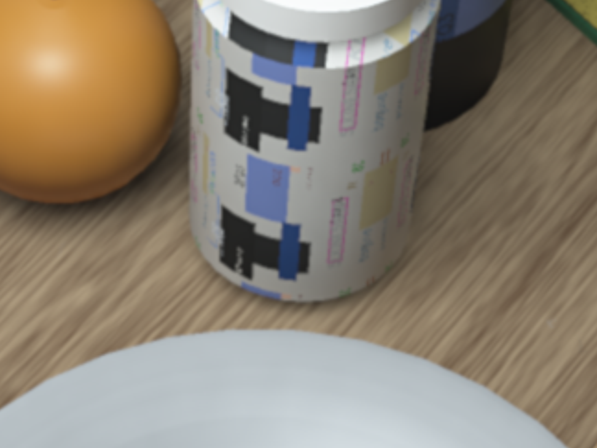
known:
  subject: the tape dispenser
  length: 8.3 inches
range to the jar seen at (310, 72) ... 23.5 inches
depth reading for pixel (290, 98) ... 23.8 inches
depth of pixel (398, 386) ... 25 inches
